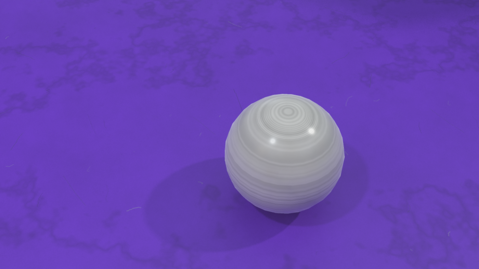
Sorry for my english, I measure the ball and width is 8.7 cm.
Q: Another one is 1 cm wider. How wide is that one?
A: 9.7 cm
